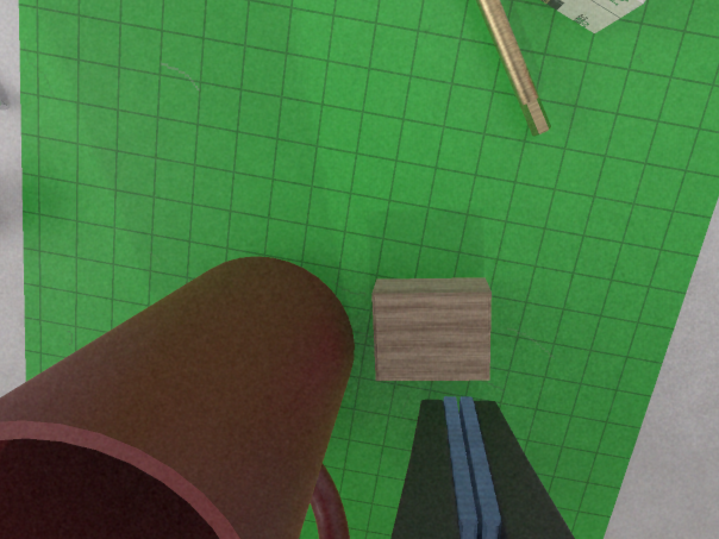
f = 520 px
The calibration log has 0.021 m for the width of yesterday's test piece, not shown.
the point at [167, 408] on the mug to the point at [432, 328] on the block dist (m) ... 0.093
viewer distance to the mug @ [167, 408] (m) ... 0.09
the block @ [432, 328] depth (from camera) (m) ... 0.164
